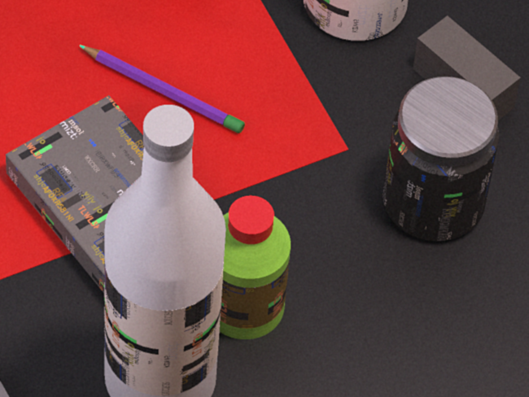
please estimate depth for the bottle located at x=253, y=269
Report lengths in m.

1.88 m.

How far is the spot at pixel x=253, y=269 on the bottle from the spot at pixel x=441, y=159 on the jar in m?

0.15 m.

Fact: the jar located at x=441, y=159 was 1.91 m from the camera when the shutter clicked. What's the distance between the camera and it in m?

1.91 m.

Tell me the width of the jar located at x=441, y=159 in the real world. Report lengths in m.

0.07 m.

